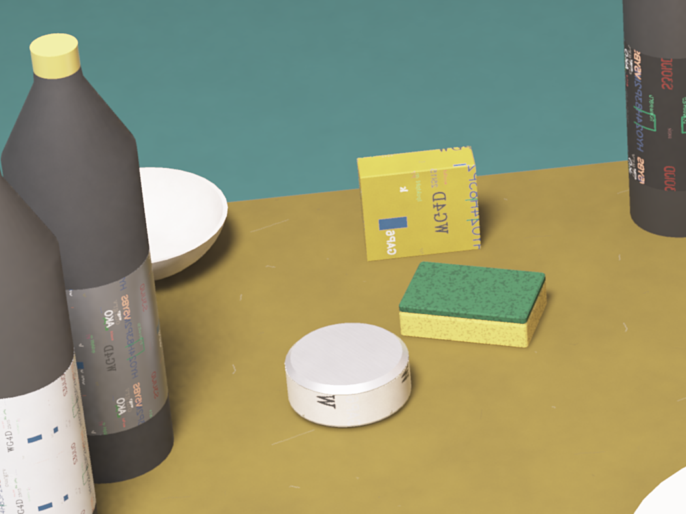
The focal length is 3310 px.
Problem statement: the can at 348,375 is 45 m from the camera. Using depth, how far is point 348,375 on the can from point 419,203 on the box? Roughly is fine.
About 0.2 m apart.
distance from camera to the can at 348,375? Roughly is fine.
About 2.2 m, going by the photo. Is 45 m a typo?
